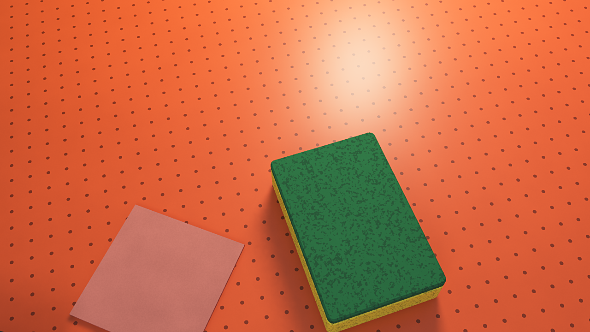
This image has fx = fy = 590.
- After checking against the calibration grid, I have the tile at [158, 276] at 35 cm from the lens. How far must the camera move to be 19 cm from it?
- That comes to 16 cm.
